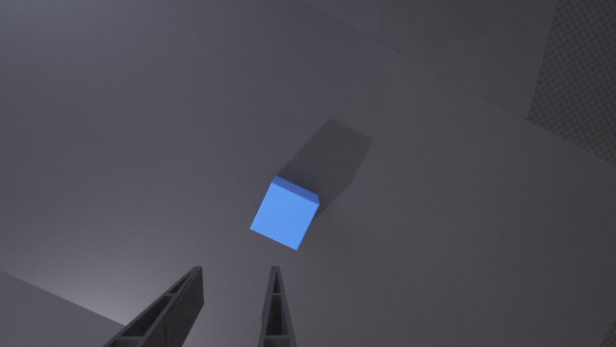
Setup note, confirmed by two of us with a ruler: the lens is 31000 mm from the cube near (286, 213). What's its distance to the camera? 31000 mm can't be right. It looks like about 272 mm.
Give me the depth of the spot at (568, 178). approximately 311 mm
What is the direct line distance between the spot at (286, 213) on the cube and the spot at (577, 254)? approximately 261 mm
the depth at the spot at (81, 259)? approximately 315 mm
